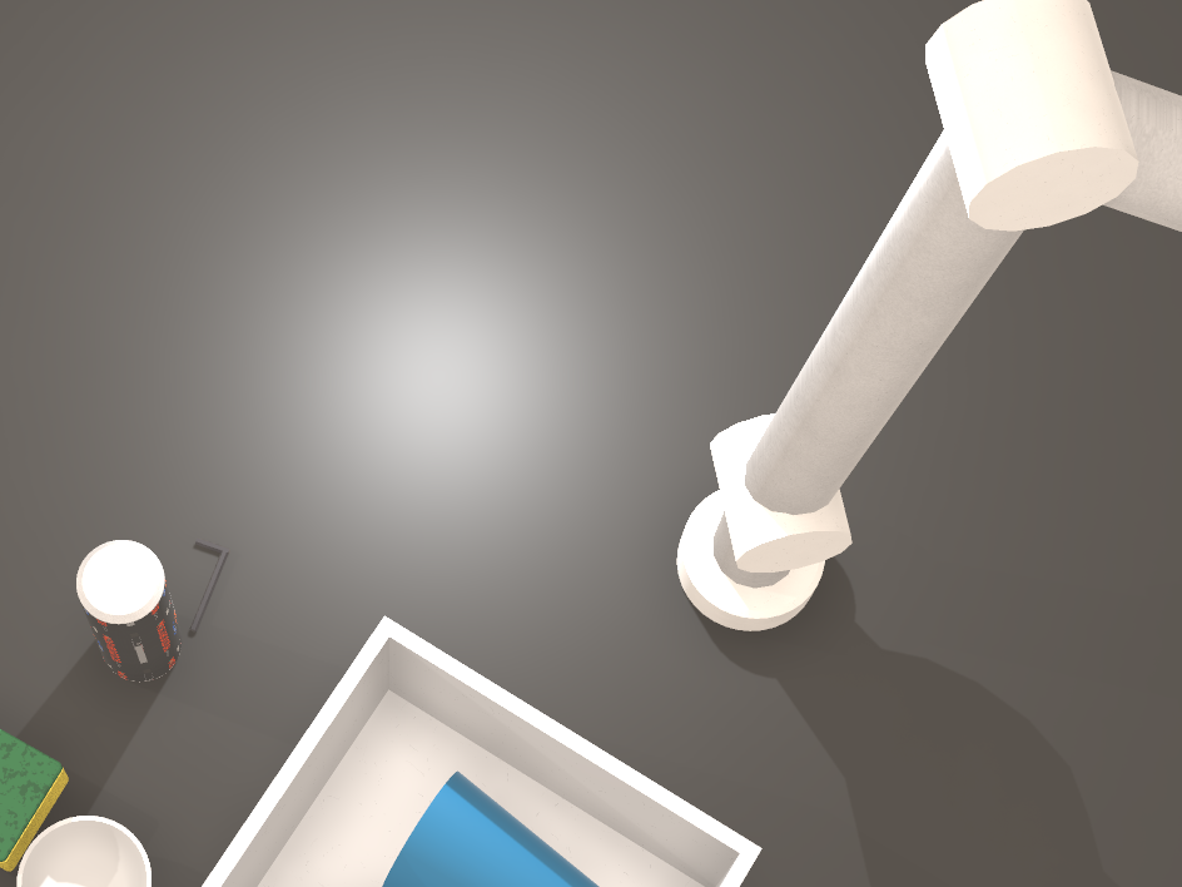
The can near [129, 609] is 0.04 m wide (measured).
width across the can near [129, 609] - 0.04 m.
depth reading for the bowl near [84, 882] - 1.12 m.
